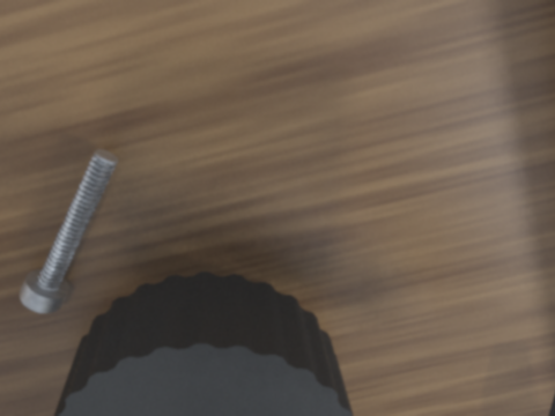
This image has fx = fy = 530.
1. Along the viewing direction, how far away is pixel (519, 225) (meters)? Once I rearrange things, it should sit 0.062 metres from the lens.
Its depth is about 0.099 metres.
